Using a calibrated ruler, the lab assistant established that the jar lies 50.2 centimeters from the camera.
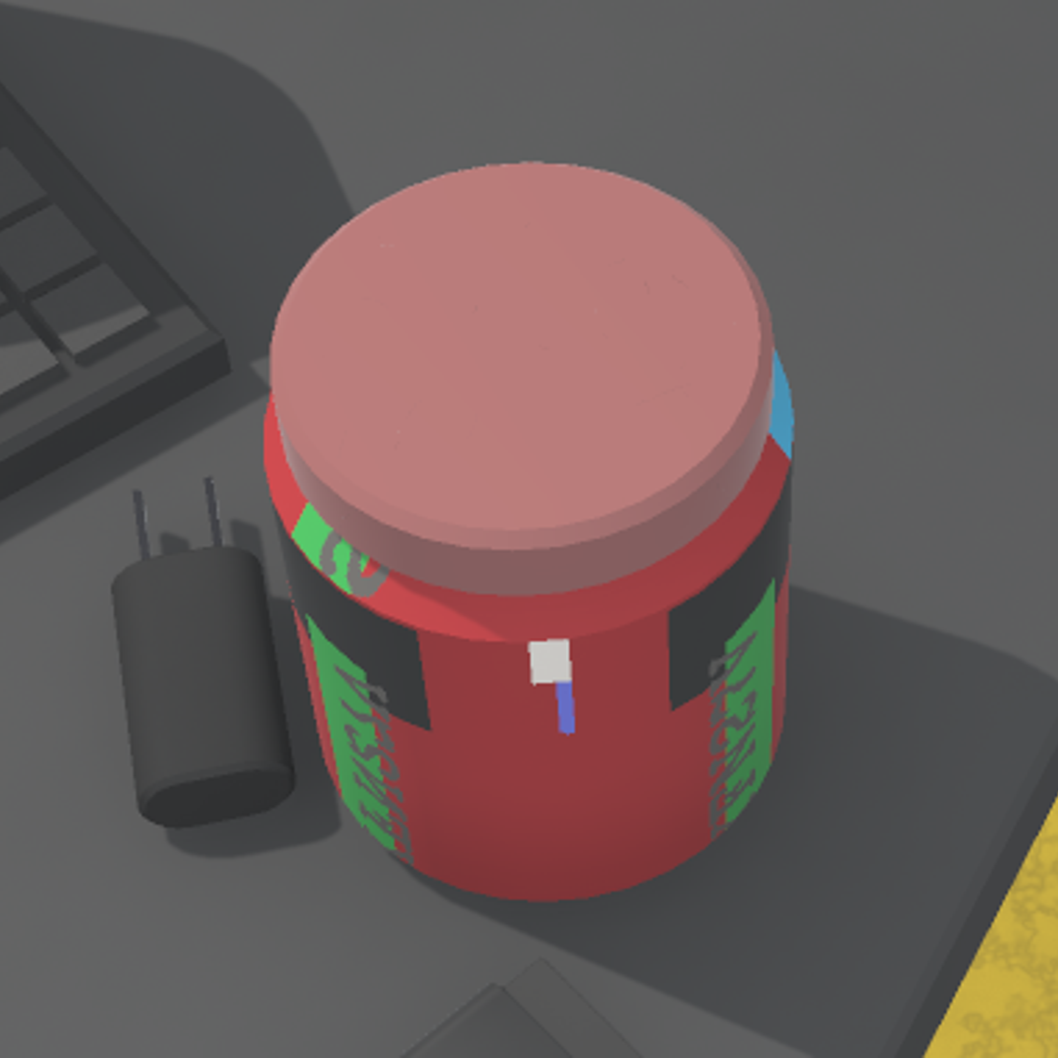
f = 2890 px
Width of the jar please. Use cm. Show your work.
Depth ≈ 50.2 cm (your figure)
Edge pixels: (279, 533), (790, 533)
Size in the image = 790 - 279 = 511 px
True size = depth · size in the image / focal length = 50.2 · 511 / 2890 = 8.9 cm
